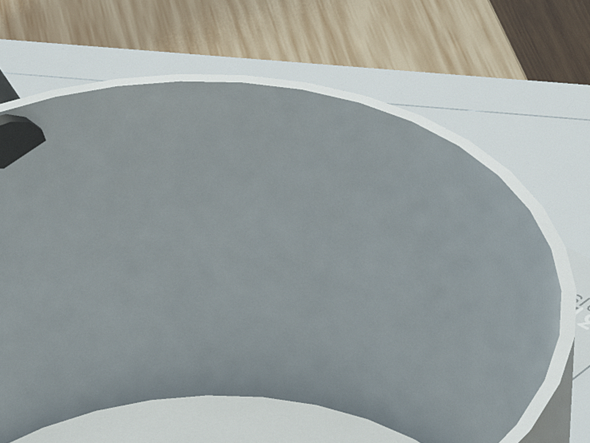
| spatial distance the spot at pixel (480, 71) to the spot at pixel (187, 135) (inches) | 32 |
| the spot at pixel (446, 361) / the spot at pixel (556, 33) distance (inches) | 80 |
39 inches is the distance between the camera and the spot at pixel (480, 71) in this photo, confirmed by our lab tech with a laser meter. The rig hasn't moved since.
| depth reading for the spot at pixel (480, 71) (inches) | 39 |
